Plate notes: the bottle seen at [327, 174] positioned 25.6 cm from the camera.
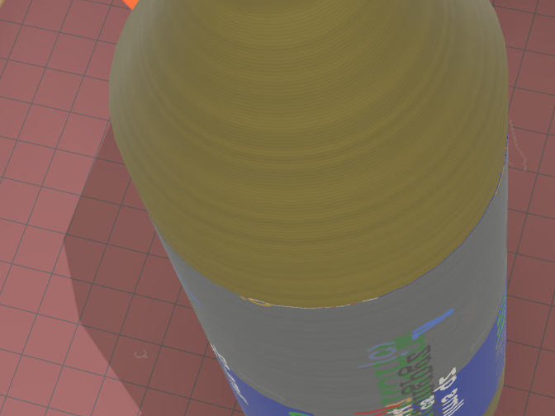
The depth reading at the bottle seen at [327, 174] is 25.6 cm.
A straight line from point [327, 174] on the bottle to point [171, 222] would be 3.2 cm long.
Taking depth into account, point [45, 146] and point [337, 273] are 19.8 cm apart.
